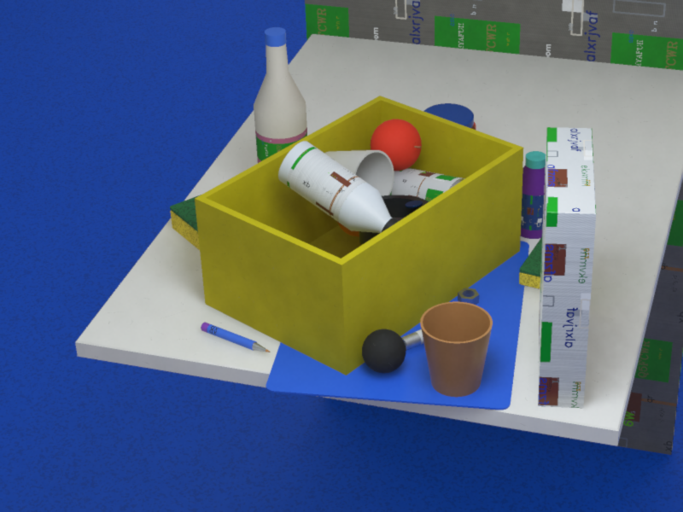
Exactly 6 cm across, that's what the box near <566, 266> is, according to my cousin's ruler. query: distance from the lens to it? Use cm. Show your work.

Actual size: about 6.0 cm (given)
Edges: (541, 266), (592, 268)
Apparent size = sqrt((592 - 541)^2 + (268 - 266)^2) = 51 px
Focal length: about 1510 px
Distance = focal length * actual size / apparent size = 1510 * 6.0 / 51 = 177.6 cm
